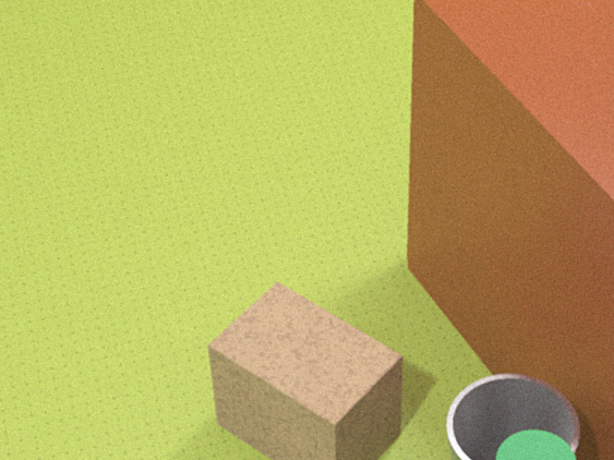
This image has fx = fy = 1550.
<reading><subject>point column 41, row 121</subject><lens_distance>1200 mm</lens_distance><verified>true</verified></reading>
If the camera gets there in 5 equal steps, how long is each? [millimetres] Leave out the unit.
240
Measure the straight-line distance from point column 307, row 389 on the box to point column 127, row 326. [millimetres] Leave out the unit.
192
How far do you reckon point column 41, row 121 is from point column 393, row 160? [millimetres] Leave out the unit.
272
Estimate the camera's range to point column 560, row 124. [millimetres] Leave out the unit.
827
